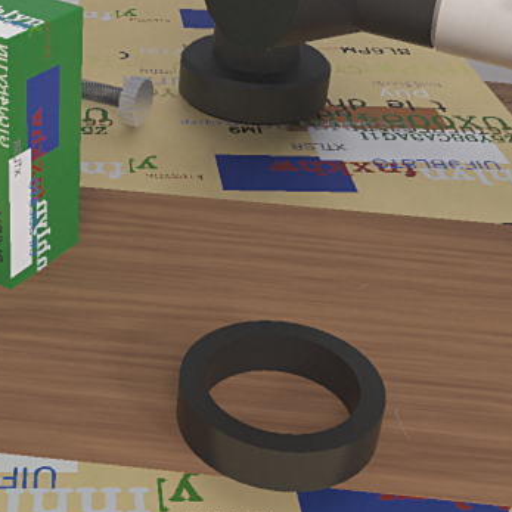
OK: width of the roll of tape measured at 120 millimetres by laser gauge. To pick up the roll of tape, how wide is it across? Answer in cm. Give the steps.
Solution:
Physical size = 12.0 cm (from the question)
There's nothing to calculate: the width is 12.0 cm.
